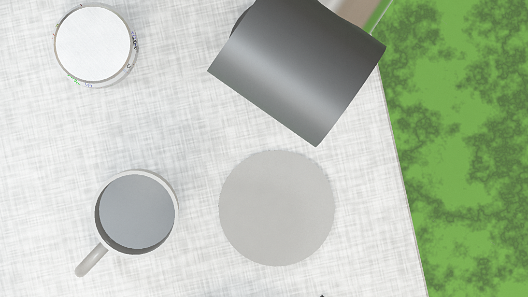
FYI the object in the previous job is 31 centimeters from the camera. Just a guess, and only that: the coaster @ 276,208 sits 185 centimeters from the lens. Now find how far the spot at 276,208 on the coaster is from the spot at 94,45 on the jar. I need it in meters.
0.23
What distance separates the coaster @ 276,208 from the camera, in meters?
2.12
